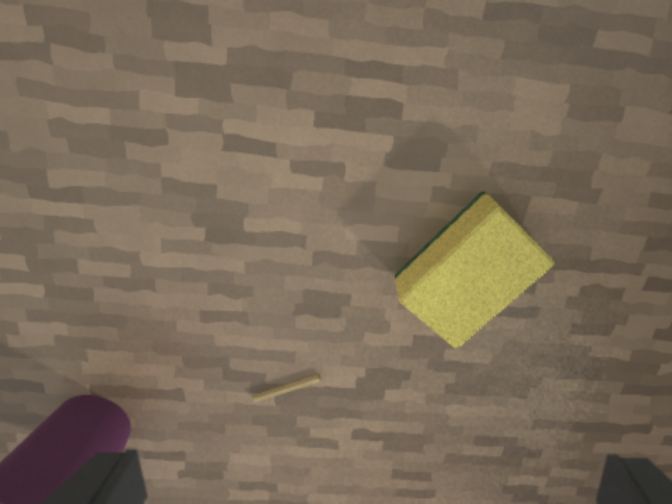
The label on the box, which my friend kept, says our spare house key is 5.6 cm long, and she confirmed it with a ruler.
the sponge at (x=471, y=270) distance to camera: 29.9 cm.
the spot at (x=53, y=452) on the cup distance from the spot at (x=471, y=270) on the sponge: 29.2 cm.
